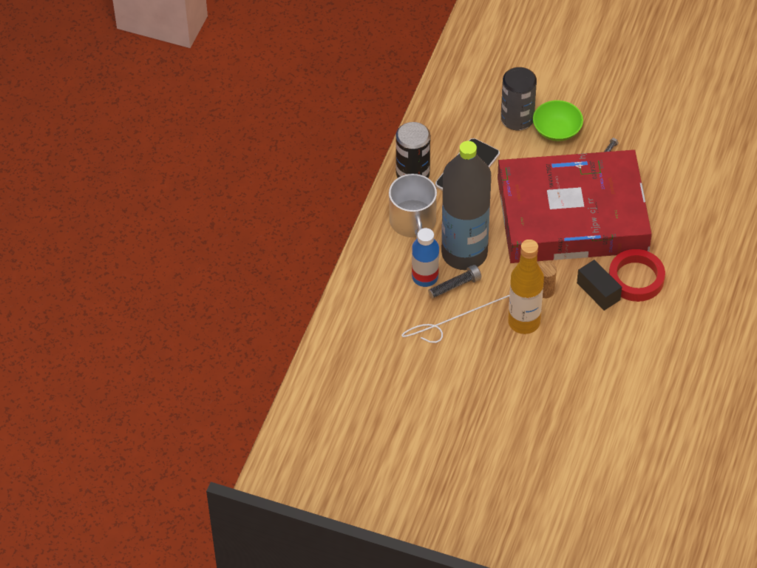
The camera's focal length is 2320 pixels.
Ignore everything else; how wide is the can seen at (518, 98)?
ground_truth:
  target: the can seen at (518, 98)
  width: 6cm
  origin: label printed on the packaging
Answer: 6cm.
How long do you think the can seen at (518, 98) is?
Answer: Around 12cm.
